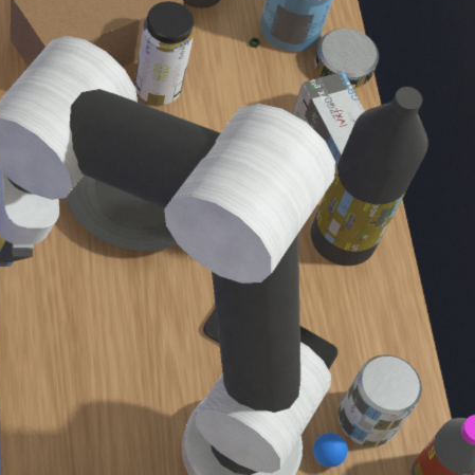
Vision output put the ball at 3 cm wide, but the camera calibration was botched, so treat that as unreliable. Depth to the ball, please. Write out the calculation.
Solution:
Physical size ≈ 3.8 cm
Edge pixels: (318, 461), (342, 438)
Size in the image = sqrt((342 - 318)^2 + (461 - 438)^2) = 33 px
Focal length ≈ 1320 px
Distance = focal length * physical size / size in the image = 1320 * 3.8 / 33 = 152.0 cm
